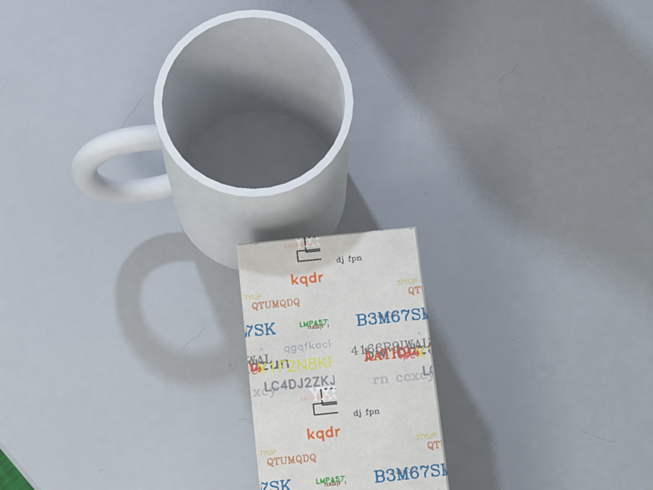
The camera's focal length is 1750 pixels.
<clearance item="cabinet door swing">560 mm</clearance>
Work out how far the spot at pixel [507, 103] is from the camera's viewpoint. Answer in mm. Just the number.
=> 762
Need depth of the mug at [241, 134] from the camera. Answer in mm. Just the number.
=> 751
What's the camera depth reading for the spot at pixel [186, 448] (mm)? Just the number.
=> 717
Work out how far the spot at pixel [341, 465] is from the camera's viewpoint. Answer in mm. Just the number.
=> 638
